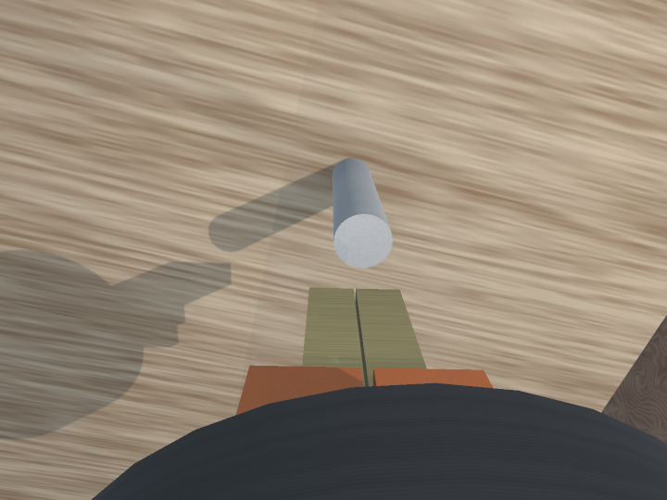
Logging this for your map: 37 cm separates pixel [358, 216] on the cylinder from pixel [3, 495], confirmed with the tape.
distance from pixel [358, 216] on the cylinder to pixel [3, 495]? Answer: 37 cm
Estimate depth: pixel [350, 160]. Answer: ~21.2 cm
